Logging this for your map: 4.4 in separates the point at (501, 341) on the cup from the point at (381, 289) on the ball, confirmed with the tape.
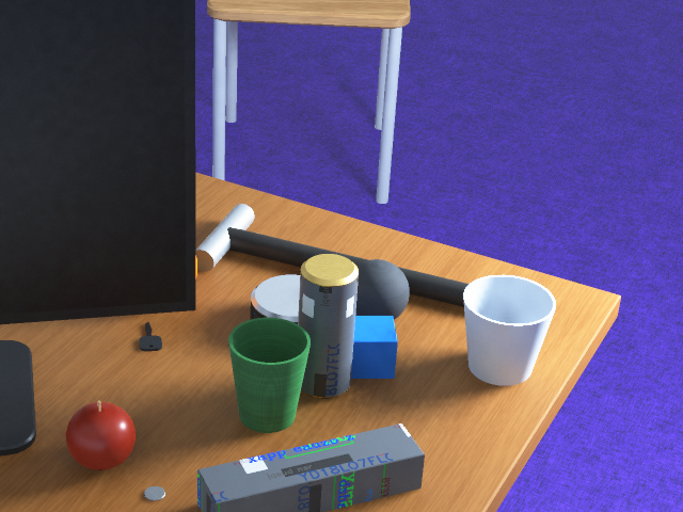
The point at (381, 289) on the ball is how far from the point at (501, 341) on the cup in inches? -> It comes to 4.4 in.
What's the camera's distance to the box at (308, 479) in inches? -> The camera is 37.5 in from the box at (308, 479).
